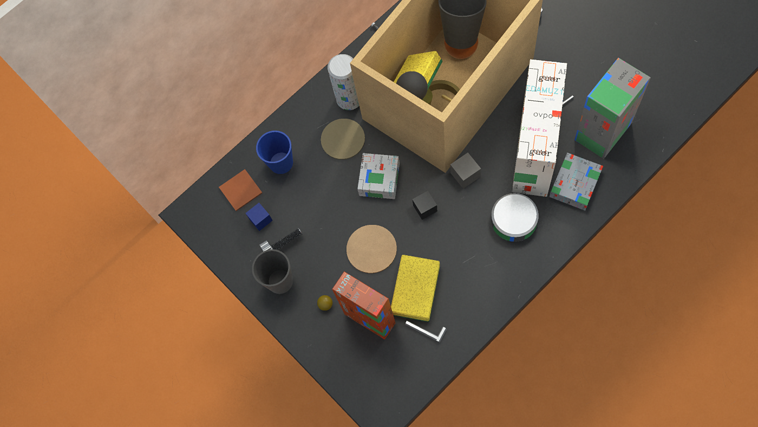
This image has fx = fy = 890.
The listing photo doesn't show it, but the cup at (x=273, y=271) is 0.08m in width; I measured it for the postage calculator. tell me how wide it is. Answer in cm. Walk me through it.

Real size ≈ 8.0 cm (your figure)
Answer: 8.0 cm
